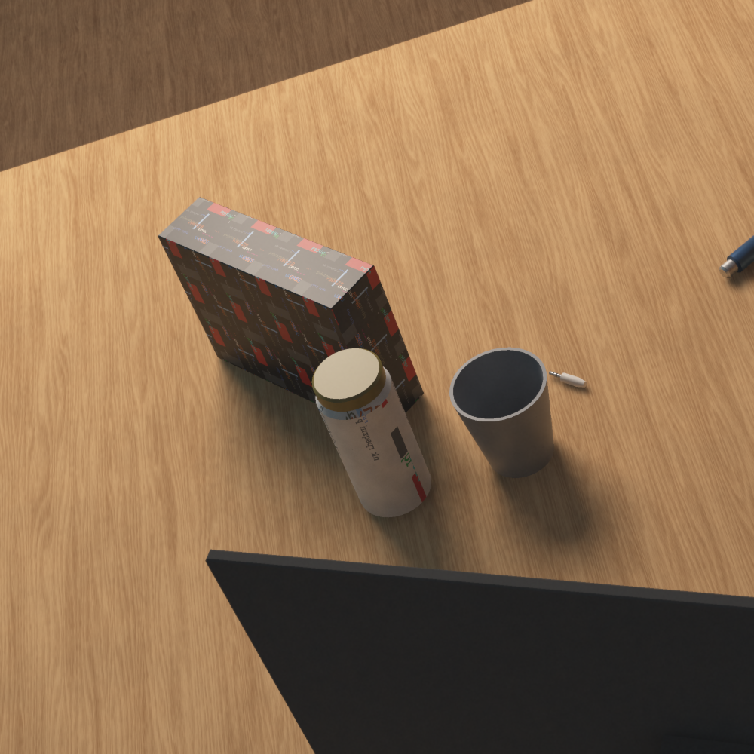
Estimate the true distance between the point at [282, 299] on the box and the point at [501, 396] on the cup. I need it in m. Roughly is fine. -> about 0.2 meters
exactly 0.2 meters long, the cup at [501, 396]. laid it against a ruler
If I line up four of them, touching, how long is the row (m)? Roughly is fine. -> 0.8 meters
